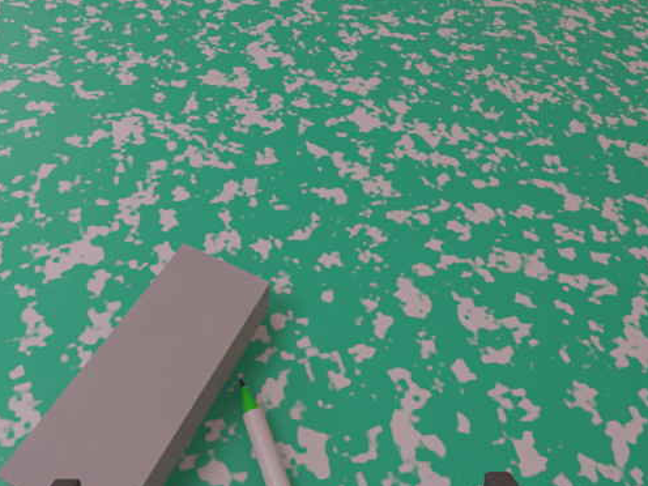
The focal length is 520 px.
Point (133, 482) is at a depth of 15.7 cm.
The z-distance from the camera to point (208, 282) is 20.6 cm.
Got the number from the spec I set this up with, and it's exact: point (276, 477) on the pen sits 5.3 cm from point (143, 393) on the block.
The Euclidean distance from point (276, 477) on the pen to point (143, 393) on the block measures 5.3 cm.
